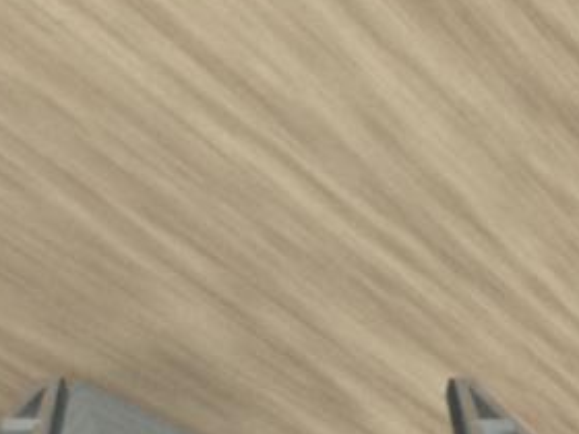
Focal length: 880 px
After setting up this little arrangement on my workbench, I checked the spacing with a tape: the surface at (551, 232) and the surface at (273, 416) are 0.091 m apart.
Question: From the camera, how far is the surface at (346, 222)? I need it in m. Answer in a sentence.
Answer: The camera is 0.221 m from the surface at (346, 222).

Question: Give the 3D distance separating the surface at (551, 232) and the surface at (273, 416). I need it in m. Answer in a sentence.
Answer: It comes to 0.091 m.

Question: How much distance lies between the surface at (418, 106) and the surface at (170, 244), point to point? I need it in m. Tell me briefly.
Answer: Straight line: 0.068 m.

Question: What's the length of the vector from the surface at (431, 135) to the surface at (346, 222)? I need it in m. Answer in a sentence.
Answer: I get 0.03 m.

